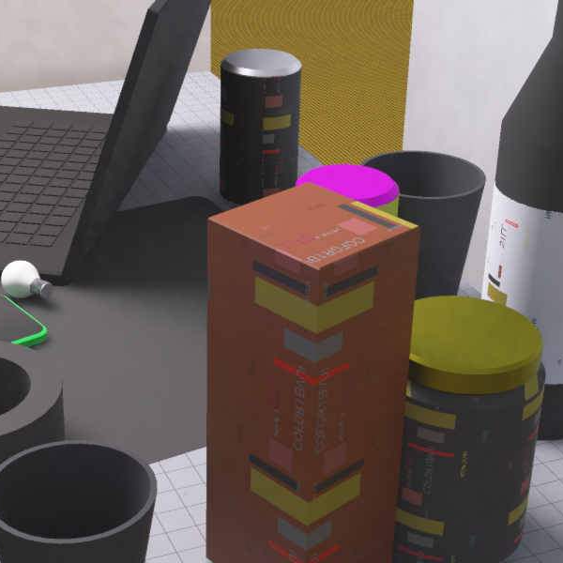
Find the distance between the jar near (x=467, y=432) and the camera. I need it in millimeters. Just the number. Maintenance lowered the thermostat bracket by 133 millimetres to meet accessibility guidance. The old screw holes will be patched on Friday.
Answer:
621
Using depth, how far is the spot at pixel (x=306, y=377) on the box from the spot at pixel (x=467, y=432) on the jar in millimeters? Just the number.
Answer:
101
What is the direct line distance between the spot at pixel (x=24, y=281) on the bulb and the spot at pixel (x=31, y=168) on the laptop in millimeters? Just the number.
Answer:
228
